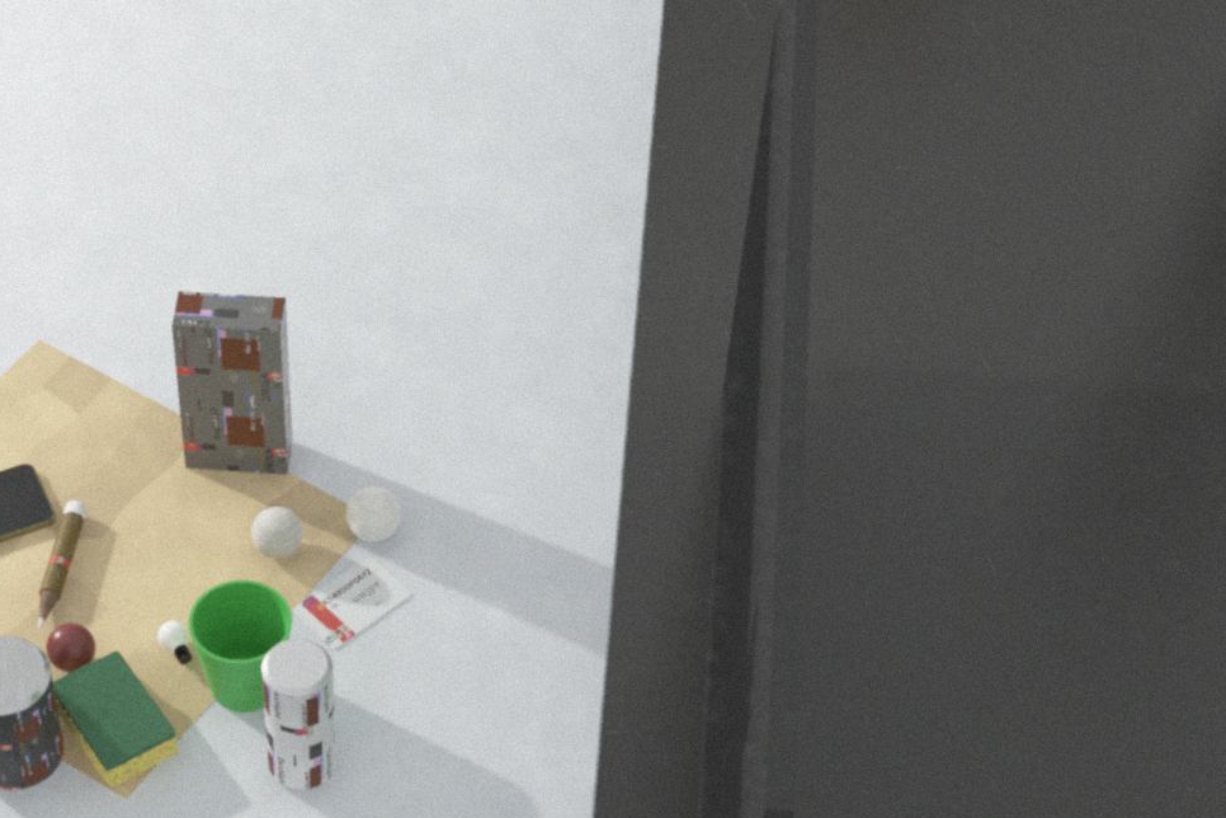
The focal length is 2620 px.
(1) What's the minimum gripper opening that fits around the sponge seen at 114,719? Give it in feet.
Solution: 0.2 feet
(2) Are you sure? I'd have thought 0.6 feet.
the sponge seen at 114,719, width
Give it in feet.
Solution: 0.2 feet
